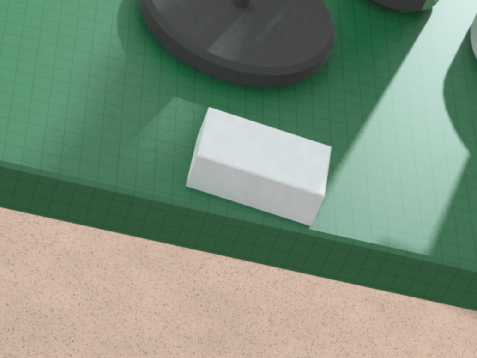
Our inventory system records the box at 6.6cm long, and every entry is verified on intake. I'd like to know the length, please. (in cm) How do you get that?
True size ≈ 6.6 cm (given)
Answer: 6.6 cm
